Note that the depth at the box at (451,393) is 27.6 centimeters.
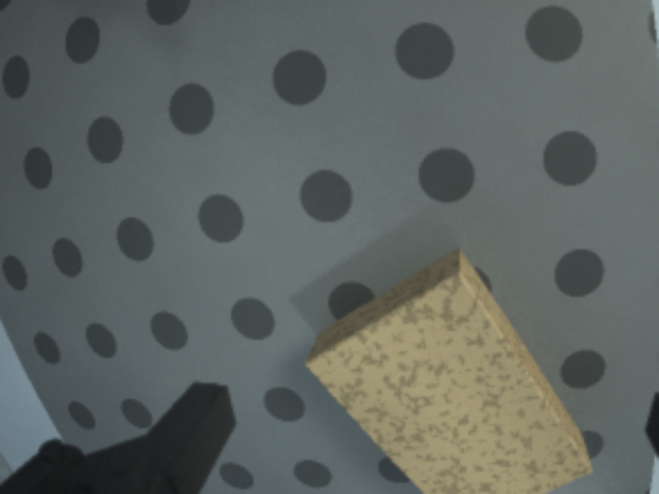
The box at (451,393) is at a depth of 27.6 centimeters.
